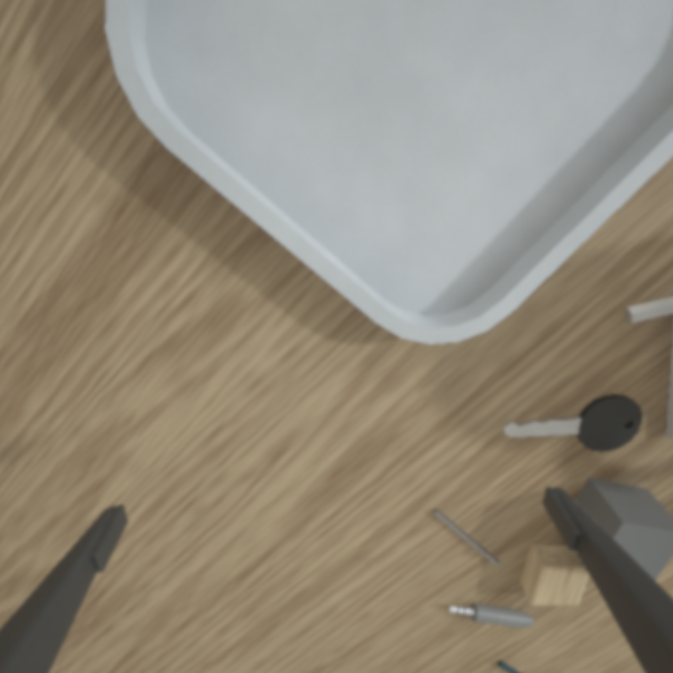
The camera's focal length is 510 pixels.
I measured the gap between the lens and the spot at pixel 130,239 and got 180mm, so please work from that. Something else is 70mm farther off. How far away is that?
250mm.

